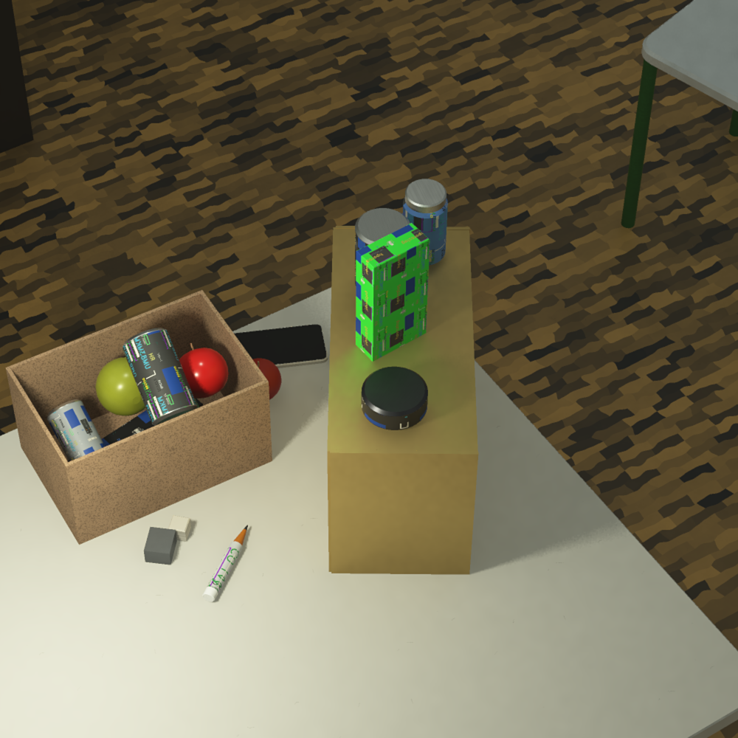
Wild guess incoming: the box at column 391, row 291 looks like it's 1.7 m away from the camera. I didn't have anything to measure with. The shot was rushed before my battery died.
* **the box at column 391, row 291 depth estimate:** 2.56 m
